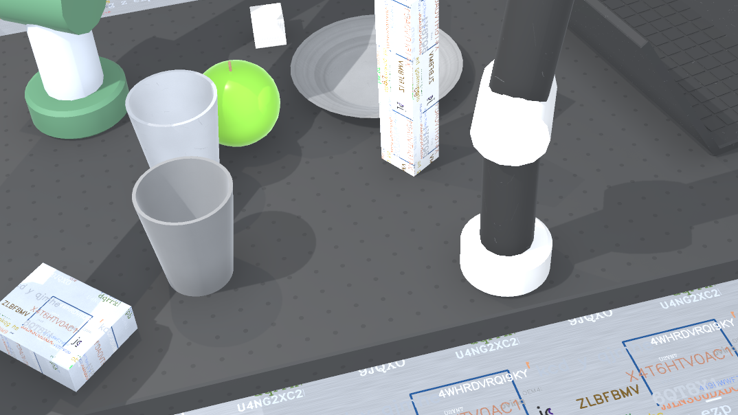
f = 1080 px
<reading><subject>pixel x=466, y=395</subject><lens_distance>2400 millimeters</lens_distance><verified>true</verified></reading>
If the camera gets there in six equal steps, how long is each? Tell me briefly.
That comes to 400 millimeters.
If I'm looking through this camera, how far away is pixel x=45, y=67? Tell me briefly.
The depth is 1343 millimeters.
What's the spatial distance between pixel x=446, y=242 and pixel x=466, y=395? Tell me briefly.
1238 millimeters
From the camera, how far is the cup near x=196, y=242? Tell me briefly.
That's 1112 millimeters.
